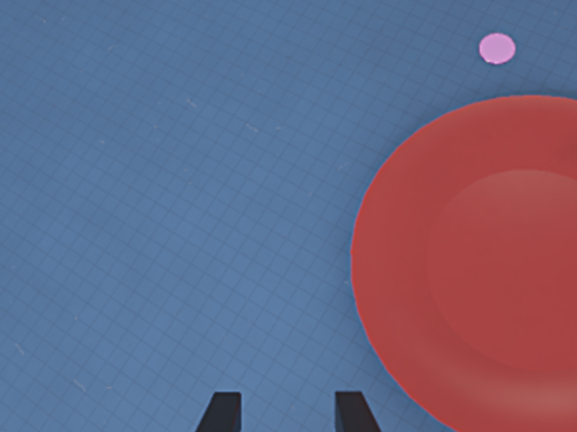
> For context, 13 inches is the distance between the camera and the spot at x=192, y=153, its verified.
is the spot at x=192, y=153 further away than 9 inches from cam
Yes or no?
yes
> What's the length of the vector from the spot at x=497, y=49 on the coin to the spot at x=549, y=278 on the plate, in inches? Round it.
approx. 6 inches
